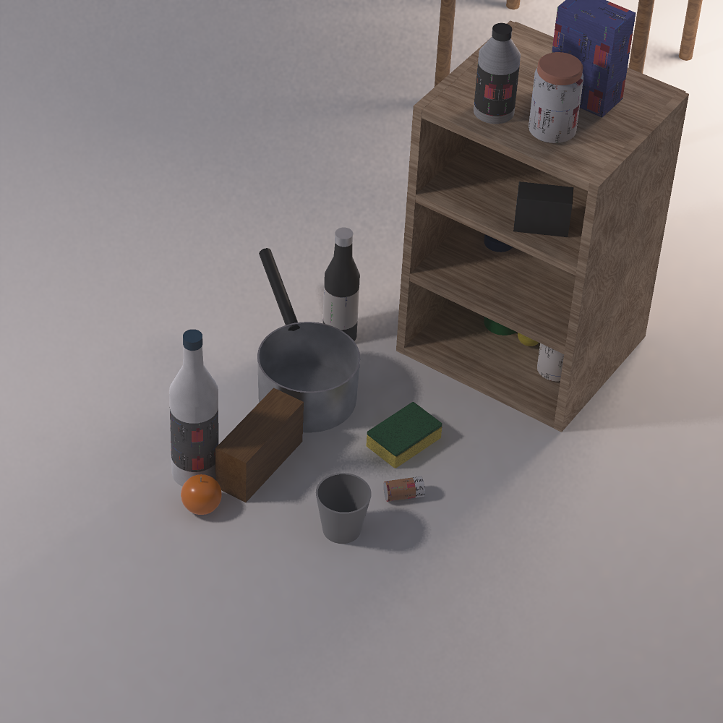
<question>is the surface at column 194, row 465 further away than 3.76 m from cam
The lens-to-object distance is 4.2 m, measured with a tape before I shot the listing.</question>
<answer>yes</answer>
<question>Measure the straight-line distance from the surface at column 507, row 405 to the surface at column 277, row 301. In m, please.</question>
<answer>The 3D distance between the surface at column 507, row 405 and the surface at column 277, row 301 comes to 0.53 m.</answer>
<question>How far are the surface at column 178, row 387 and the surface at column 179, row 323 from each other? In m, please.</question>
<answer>In the real scene, the surface at column 178, row 387 and the surface at column 179, row 323 are separated by 0.53 m, point to point.</answer>
